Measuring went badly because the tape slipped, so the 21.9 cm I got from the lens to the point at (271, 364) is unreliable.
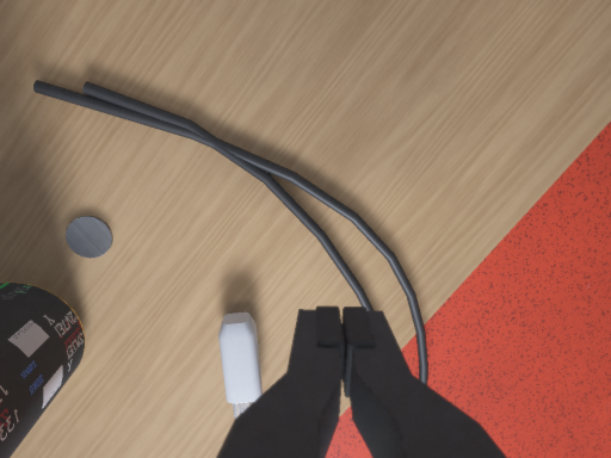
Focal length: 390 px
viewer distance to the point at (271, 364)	19.1 cm
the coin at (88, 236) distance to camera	16.3 cm
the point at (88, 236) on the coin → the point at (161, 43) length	8.4 cm
